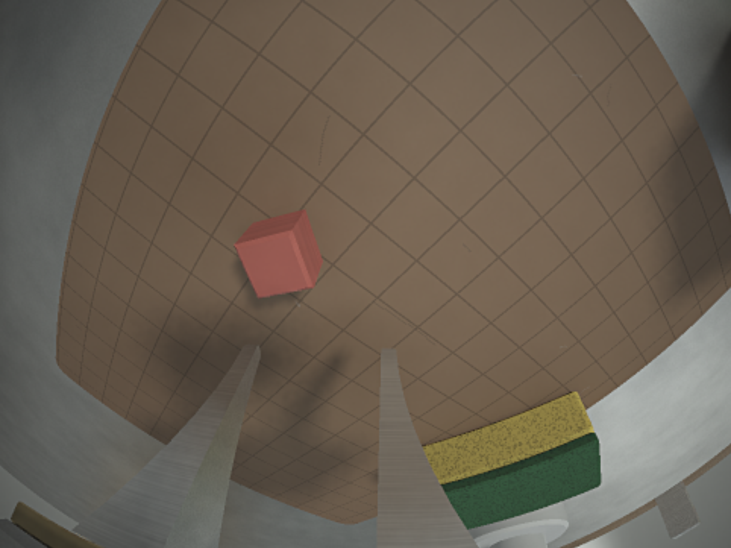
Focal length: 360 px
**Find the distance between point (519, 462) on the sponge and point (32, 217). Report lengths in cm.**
approximately 24.6 centimeters

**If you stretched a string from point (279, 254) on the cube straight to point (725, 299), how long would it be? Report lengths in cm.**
approximately 20.4 centimeters

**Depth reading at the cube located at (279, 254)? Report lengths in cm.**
approximately 9.3 centimeters

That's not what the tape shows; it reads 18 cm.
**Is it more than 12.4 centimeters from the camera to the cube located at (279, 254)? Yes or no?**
yes

